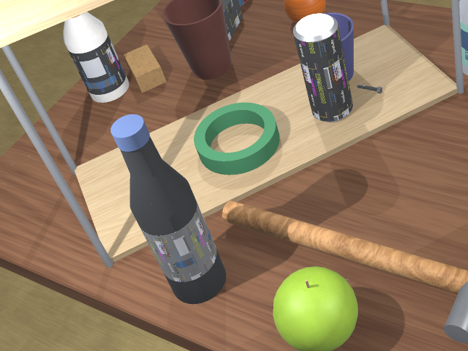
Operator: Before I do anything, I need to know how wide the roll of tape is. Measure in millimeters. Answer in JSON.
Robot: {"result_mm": 102}
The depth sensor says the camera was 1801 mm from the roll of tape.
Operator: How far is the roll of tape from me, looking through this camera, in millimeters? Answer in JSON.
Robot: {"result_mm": 1801}
